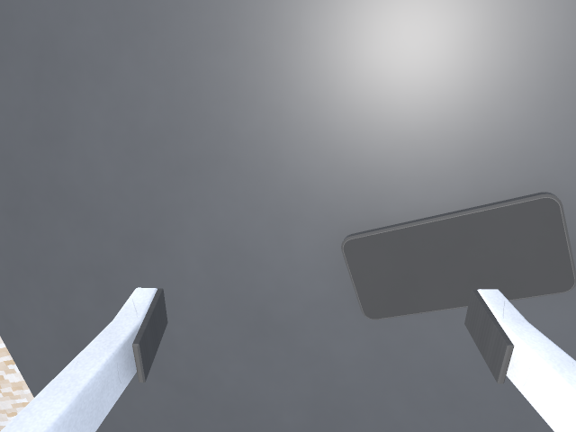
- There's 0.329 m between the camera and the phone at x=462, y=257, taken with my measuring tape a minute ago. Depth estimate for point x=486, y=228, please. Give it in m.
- 0.317 meters
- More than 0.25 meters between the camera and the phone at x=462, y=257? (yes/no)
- yes
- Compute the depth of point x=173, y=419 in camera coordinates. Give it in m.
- 0.486 meters
